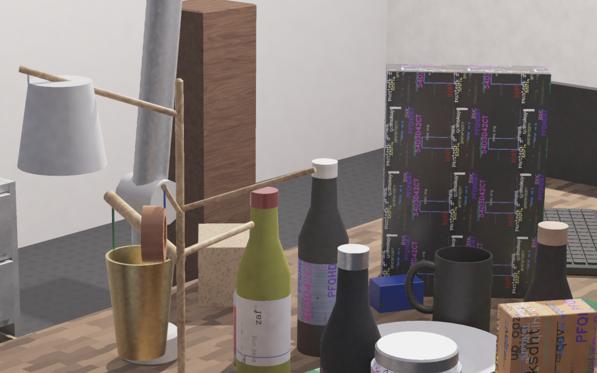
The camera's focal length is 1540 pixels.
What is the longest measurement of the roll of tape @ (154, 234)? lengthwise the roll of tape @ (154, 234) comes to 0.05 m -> 0.05 m.
